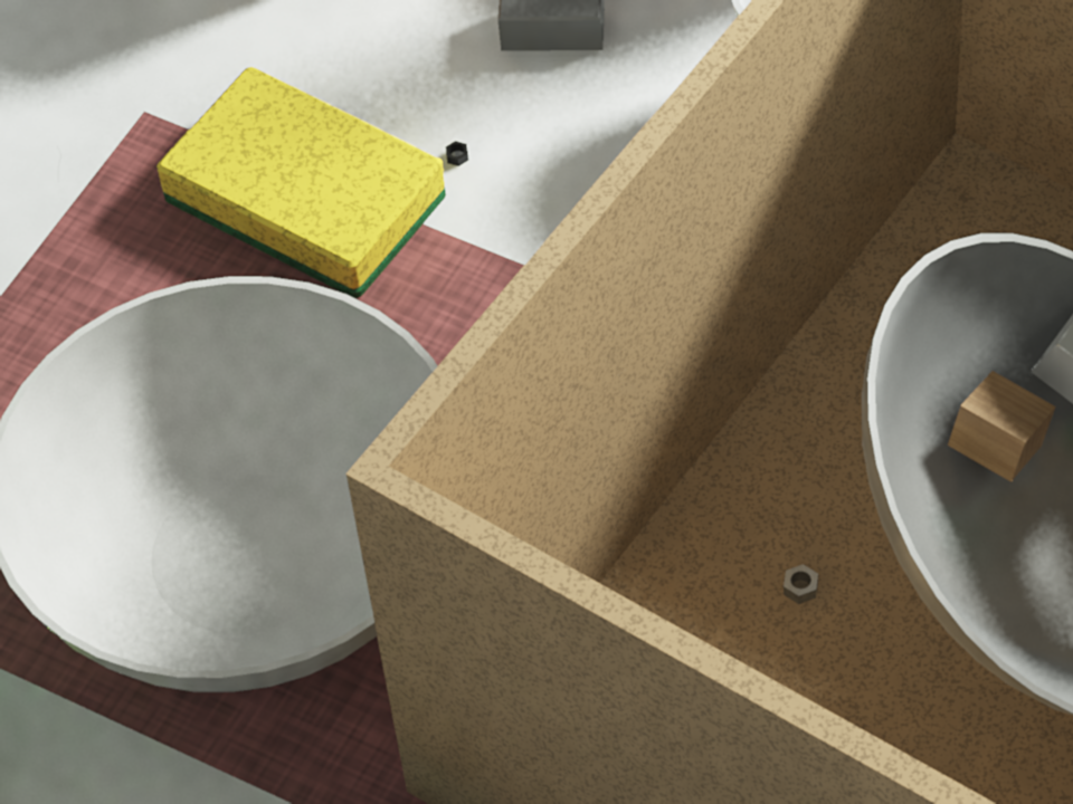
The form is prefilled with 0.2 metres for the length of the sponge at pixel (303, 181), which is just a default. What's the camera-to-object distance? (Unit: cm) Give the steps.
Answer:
Physical span ≈ 10.8 cm
Edges: (193, 124), (411, 236)
Span in pixels = √((411 - 193)² + (236 - 124)²) = 245 px
Focal length ≈ 3490 px
Distance from the camera = focal length × physical span / span in pixels = 3490 × 10.8 / 245 = 153.8 cm
